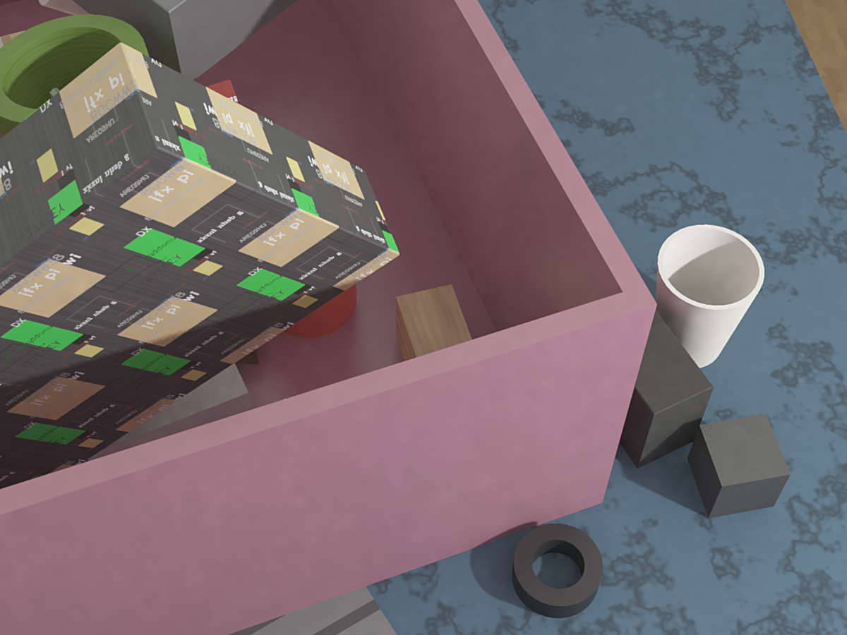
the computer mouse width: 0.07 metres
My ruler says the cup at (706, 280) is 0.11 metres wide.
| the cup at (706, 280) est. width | 0.11 metres |
